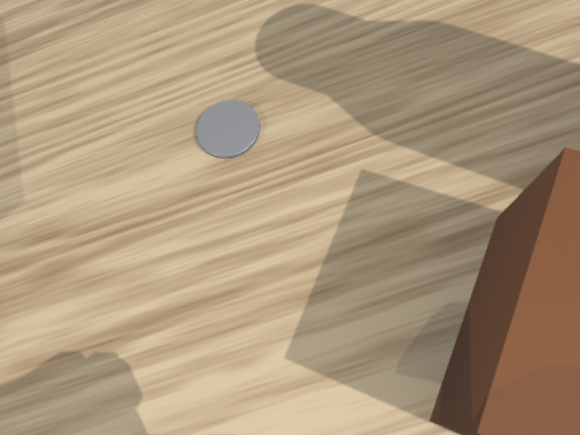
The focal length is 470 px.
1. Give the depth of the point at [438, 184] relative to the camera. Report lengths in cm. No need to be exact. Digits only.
16
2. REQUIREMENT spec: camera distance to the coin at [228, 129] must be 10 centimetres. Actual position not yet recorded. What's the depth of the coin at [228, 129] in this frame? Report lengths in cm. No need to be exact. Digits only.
17
